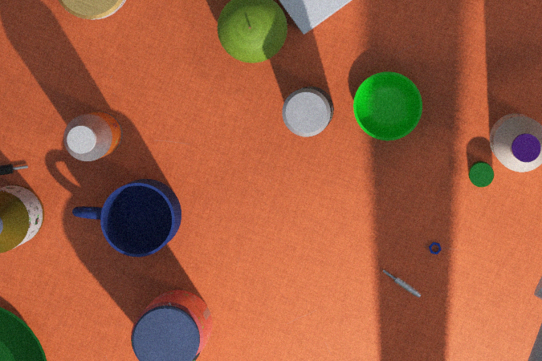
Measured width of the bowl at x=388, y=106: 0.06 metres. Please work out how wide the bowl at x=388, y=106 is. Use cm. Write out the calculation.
Actual size ~ 6.0 cm (given)
No estimate is needed, so the answer is 6.0 cm.
